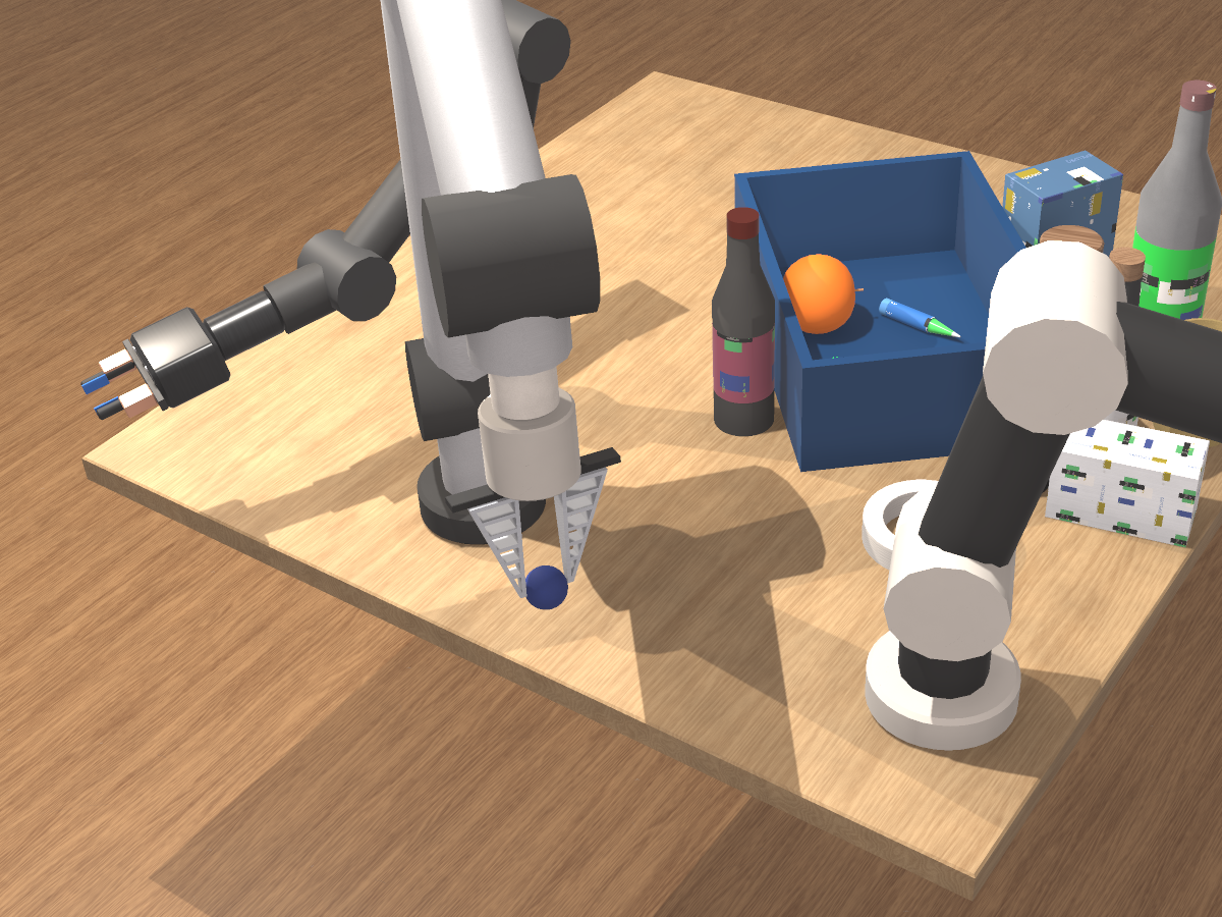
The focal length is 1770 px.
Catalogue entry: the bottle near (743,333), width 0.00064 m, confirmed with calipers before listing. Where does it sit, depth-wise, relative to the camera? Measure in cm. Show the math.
0.00064 m can't be right, so I'll go by the picture.
Physical size ≈ 5.9 cm
Opposite edges: (712, 321), (774, 321)
Size in the image = 774 - 712 = 62 px
Distance = focal length × physical size / size in the image = 1770 × 5.9 / 62 = 168.4 cm
